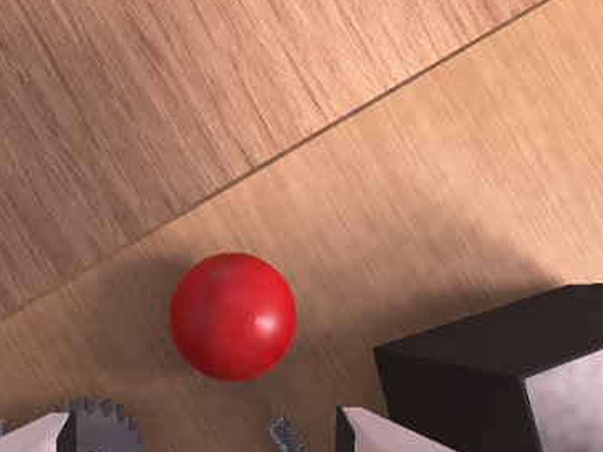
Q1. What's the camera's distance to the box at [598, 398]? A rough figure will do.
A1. About 0.15 m

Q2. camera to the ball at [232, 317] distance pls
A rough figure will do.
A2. About 0.14 m

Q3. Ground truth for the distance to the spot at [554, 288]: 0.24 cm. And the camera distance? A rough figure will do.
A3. About 0.24 m, going by the photo. Is 0.24 cm a typo?

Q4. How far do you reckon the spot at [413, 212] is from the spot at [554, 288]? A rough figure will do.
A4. About 0.07 m

